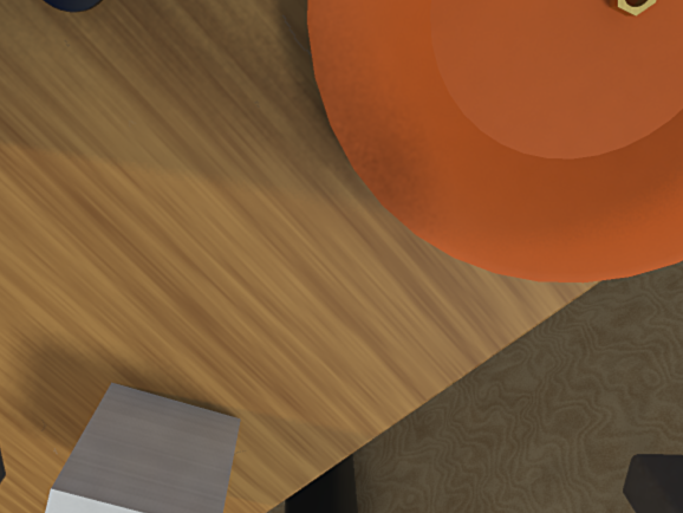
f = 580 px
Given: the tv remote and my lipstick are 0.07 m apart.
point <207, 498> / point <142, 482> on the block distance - 0.019 m.
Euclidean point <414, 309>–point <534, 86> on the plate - 0.076 m.
